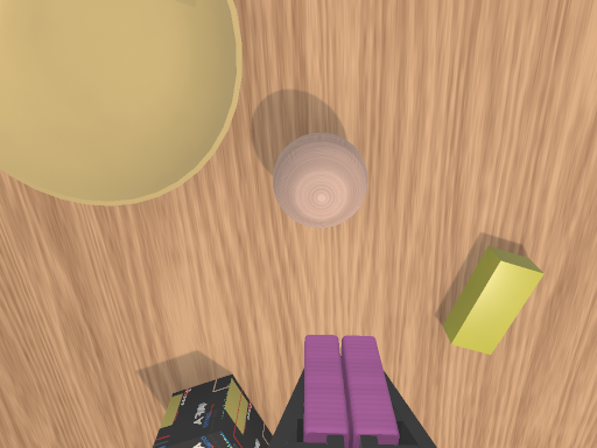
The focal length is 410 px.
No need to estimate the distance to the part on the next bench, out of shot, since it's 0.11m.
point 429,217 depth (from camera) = 0.29m.
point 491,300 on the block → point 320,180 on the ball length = 0.16m.
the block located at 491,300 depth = 0.29m.
